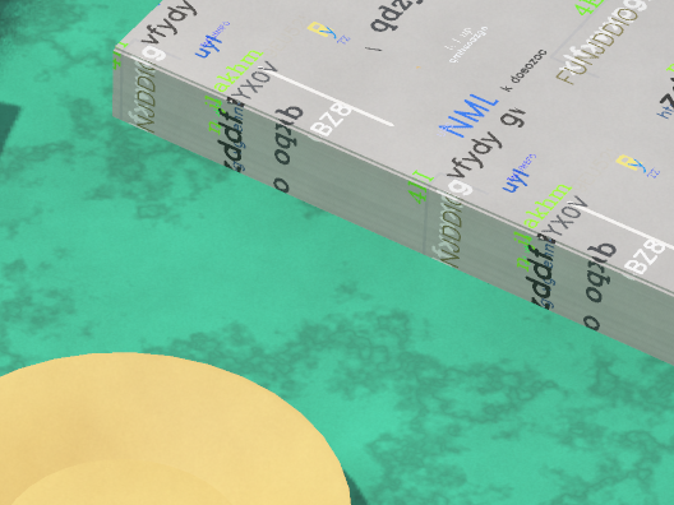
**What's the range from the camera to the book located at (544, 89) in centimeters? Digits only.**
211

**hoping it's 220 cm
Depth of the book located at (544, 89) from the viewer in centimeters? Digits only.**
211

